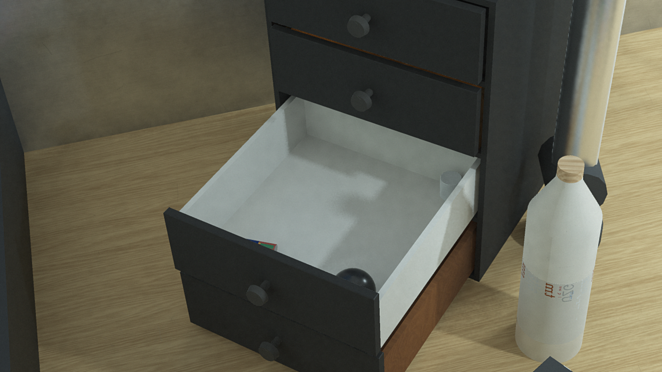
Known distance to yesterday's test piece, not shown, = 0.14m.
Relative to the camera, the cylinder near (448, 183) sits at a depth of 1.47m.
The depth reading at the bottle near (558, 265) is 1.31m.
